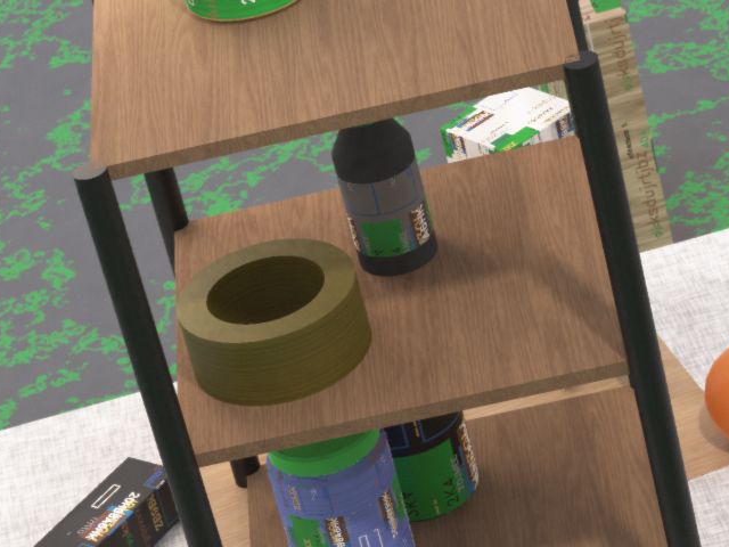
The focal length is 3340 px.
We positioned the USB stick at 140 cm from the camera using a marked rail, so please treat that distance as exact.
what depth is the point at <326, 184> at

about 451 cm

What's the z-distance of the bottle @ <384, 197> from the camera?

about 213 cm

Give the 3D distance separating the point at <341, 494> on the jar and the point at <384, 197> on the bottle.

about 19 cm

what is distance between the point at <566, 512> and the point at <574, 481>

about 3 cm

